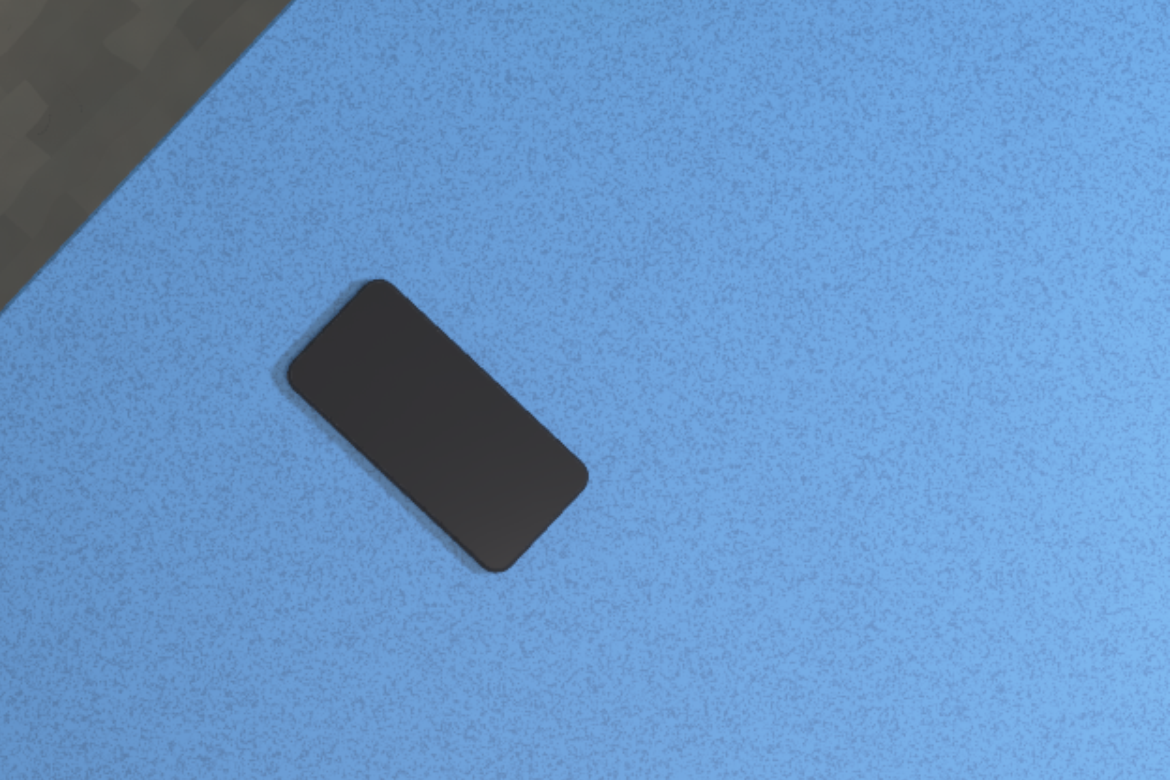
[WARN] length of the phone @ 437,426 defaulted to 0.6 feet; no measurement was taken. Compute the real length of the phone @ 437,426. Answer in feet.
0.5 feet
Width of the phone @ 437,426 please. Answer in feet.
0.2 feet
